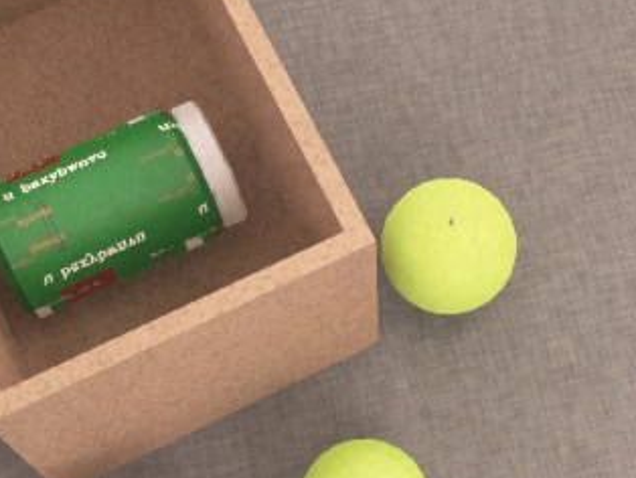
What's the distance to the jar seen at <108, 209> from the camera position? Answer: 0.831 m
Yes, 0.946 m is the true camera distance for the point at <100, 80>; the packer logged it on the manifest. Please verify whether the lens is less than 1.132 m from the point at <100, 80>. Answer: Yes
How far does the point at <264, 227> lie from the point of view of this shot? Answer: 0.907 m
